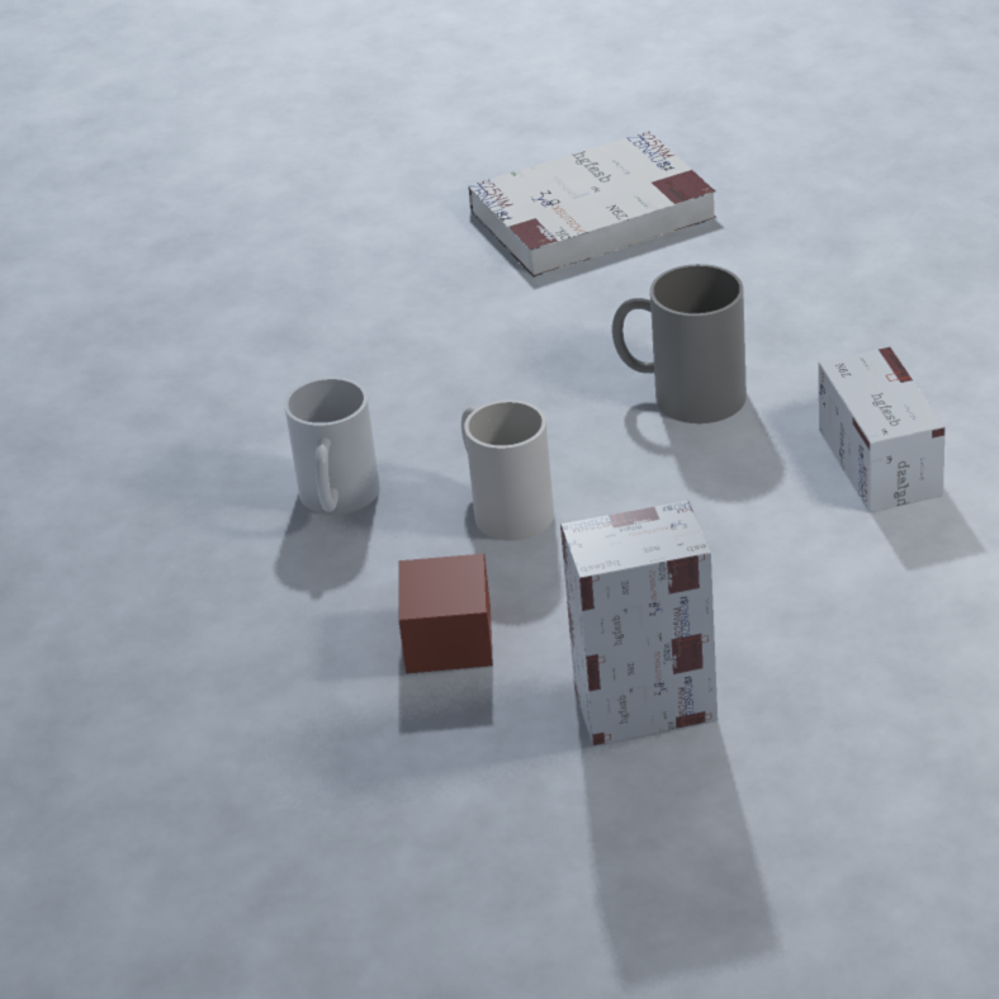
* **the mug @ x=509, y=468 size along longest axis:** 11 cm
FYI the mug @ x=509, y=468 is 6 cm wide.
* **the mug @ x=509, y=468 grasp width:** 6 cm
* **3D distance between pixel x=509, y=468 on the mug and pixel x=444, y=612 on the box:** 15 cm
